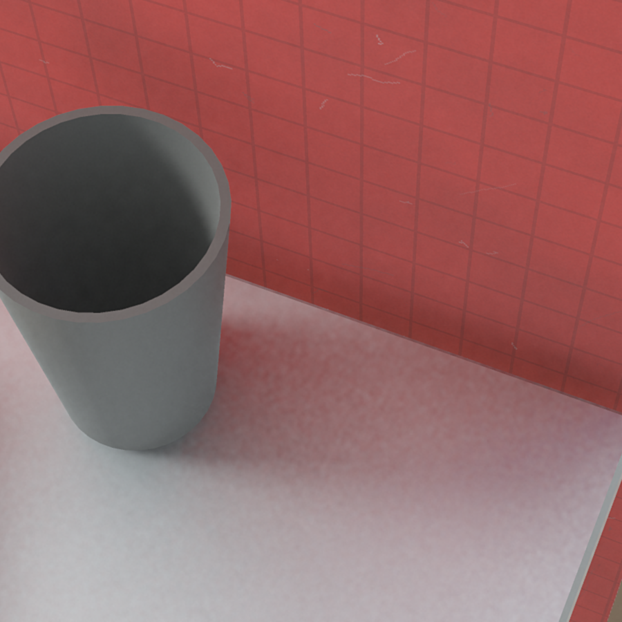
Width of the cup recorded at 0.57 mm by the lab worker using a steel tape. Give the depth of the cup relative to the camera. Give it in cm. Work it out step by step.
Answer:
0.57 mm can't be right, so I'll go by the picture.
Physical size ~ 6.9 cm
Edge pixels: (21, 332), (230, 209)
Size in the image = sqrt((230 - 21)**2 + (332 - 209)**2) = 243 px
Focal length ~ 1710 px
Distance = focal length * physical size / size in the image = 1710 * 6.9 / 243 = 48.6 cm
